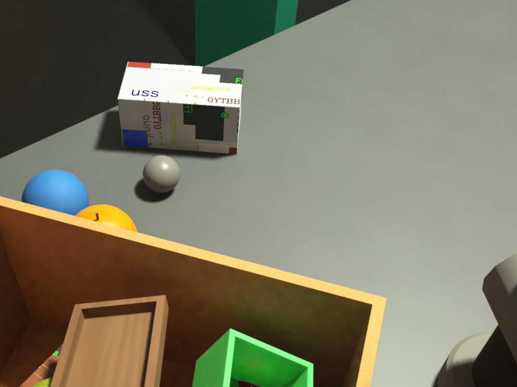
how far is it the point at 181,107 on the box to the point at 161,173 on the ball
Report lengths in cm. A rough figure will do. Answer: 8 centimetres.
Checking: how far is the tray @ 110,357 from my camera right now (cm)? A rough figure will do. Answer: 47 centimetres.
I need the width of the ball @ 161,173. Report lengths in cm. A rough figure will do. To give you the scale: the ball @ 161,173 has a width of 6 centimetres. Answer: 6 centimetres.
